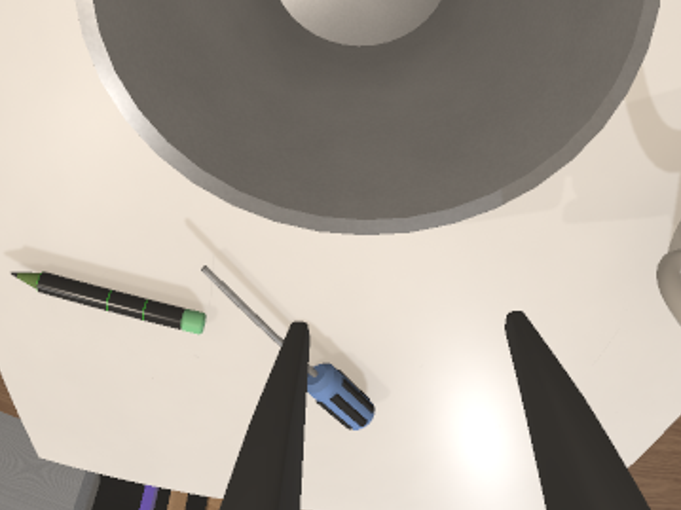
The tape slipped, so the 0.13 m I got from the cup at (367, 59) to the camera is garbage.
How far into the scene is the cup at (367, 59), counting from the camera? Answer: 0.138 m
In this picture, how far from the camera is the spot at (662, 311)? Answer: 0.216 m
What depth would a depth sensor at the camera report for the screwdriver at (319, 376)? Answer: 0.224 m
